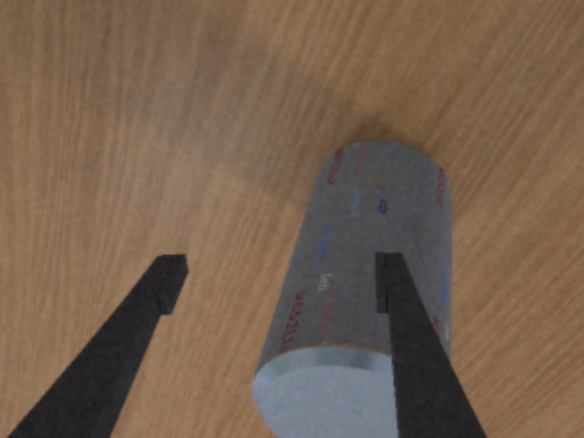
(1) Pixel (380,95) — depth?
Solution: 248 mm
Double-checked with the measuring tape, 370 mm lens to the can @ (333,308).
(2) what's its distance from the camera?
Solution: 370 mm
